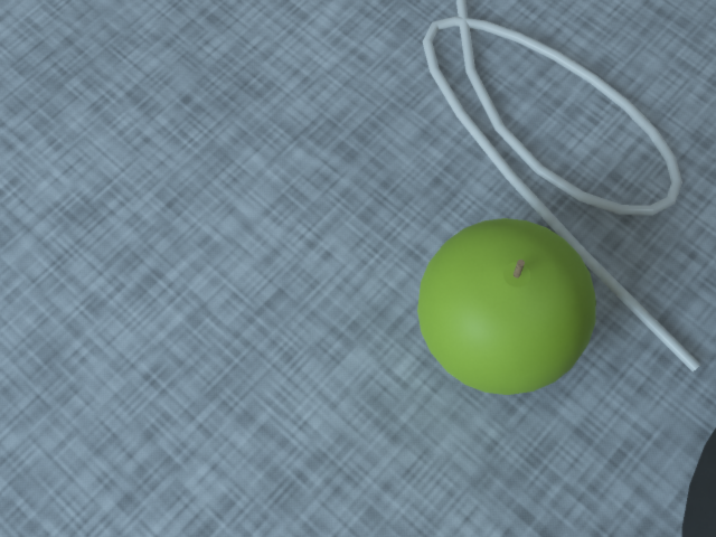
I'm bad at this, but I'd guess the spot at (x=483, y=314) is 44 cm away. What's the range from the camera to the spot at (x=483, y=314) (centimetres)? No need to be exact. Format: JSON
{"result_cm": 34}
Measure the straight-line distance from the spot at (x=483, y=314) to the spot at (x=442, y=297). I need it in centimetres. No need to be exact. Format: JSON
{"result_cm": 2}
